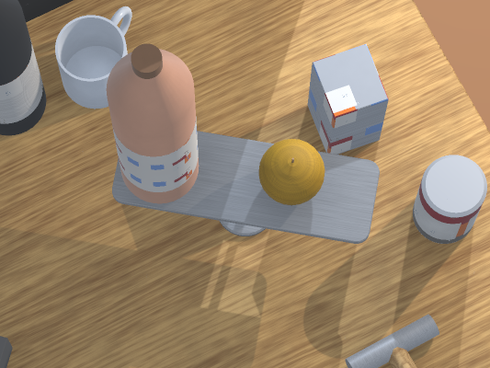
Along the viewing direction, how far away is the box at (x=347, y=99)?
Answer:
1.98 metres.
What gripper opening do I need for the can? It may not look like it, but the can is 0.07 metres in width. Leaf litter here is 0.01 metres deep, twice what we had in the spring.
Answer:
0.07 metres.
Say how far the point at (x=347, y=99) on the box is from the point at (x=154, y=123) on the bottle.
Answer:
0.3 metres.
